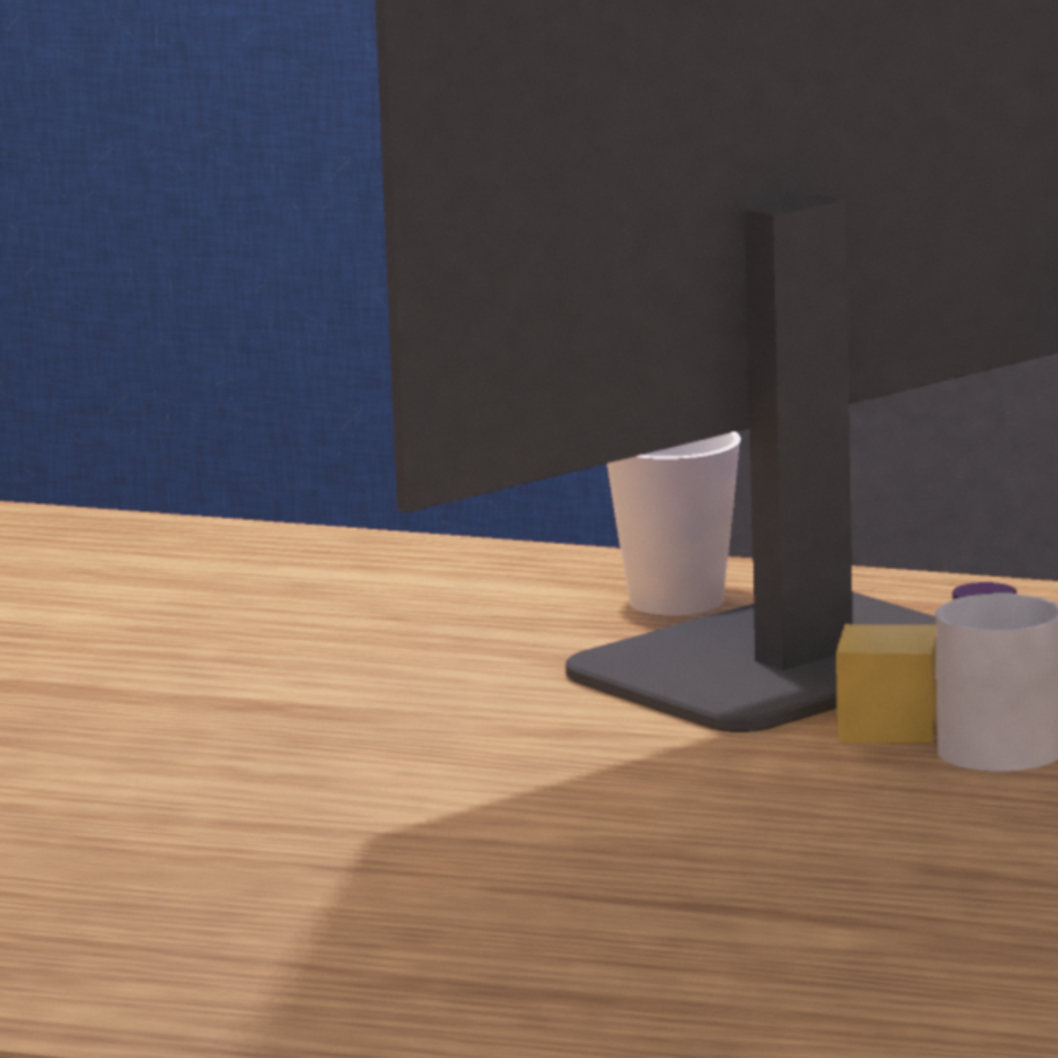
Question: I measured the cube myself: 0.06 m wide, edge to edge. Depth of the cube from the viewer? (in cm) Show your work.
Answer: Real size = 6.0 cm, as given
Edge pixels: (837, 683), (936, 683)
Apparent size = 936 - 837 = 99 px
Focal length ≈ 5180 px
Distance from the camera = focal length · real size / apparent size = 5180 · 6.0 / 99 = 313.9 cm
